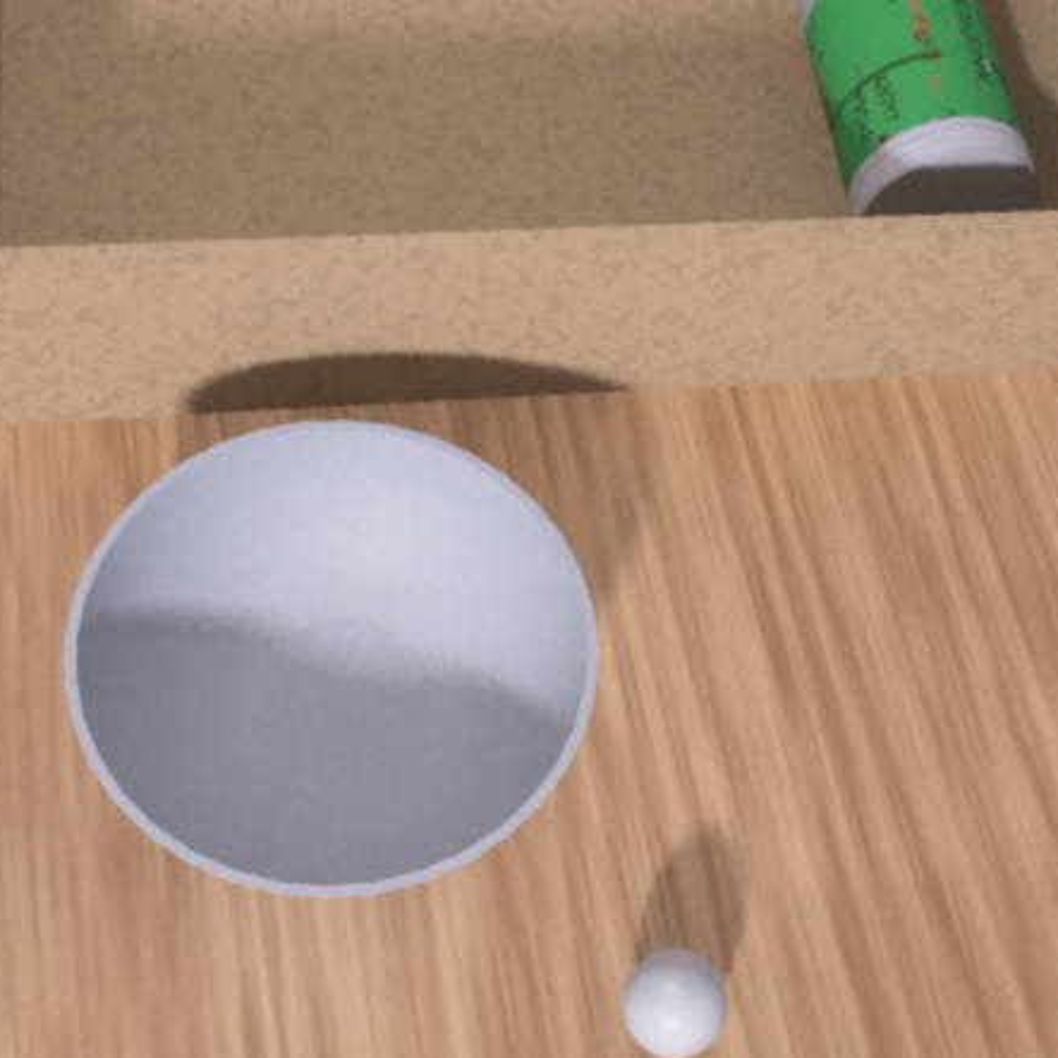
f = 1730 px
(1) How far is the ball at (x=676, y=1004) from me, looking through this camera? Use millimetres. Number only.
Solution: 454
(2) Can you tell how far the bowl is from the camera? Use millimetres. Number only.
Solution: 512
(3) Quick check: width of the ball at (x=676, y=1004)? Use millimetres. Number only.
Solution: 27
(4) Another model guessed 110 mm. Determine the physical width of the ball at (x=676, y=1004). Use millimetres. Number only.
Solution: 27
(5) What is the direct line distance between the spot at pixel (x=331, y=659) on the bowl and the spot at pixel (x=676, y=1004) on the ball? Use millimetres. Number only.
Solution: 145
